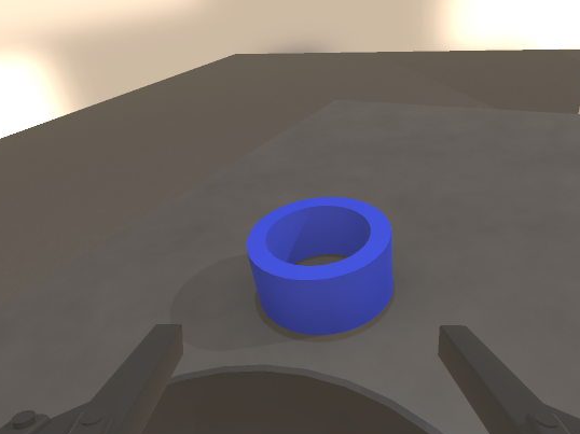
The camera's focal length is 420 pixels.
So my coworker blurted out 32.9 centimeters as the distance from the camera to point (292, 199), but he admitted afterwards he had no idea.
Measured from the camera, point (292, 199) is 45.3 centimeters away.
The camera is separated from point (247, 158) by 56.8 centimeters.
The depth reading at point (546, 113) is 54.9 centimeters.
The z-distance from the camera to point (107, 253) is 41.7 centimeters.
